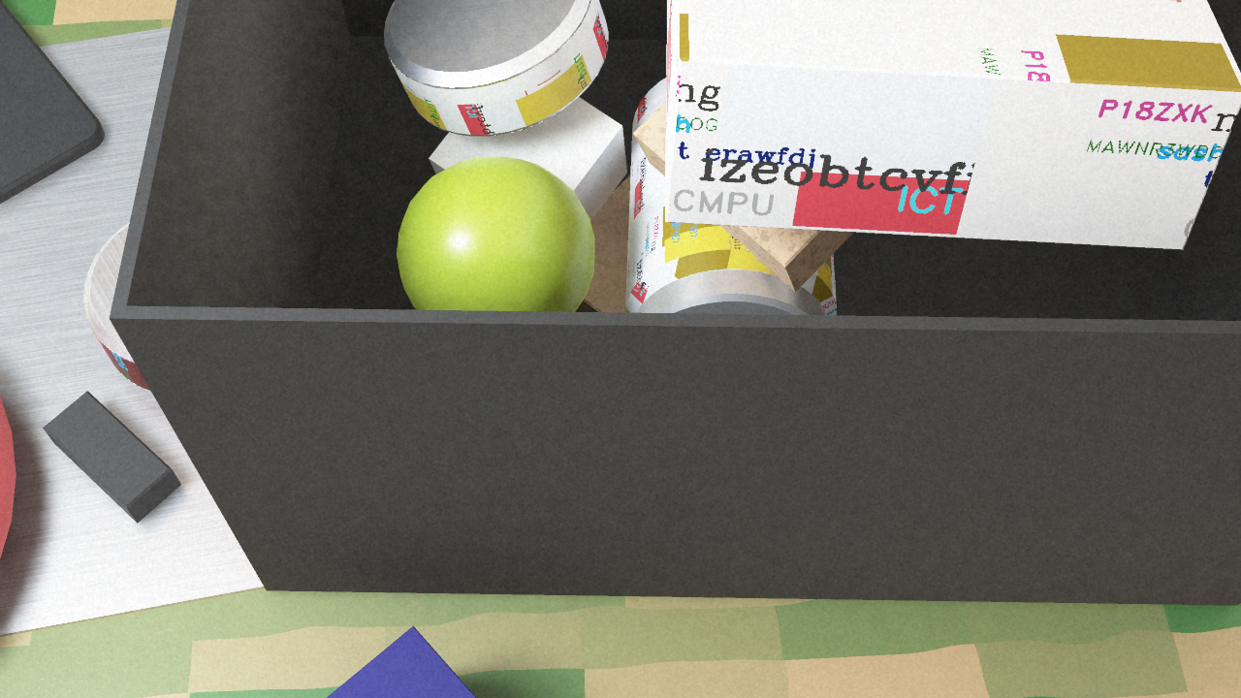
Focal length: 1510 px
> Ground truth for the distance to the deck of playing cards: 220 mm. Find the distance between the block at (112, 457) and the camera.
About 636 mm.
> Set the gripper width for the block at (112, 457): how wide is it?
25 mm
